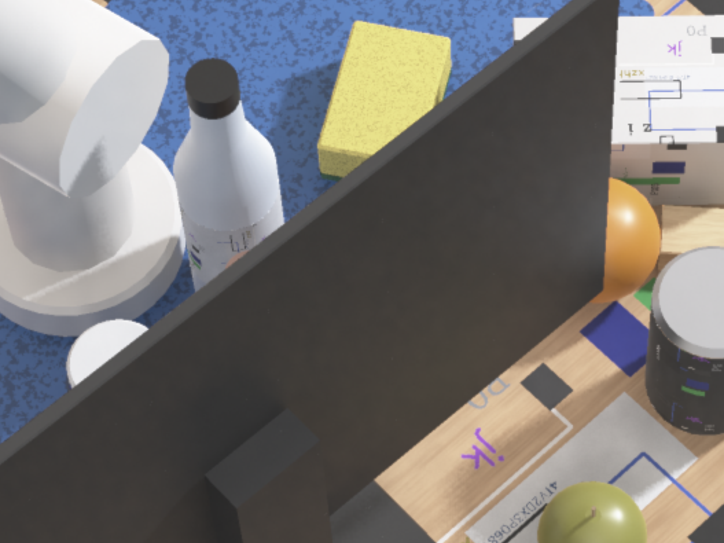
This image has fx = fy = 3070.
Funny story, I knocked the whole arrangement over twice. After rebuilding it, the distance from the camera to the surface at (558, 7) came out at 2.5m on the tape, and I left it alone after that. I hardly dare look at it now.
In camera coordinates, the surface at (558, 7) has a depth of 2.5m.
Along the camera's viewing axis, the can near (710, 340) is 2.2m out.
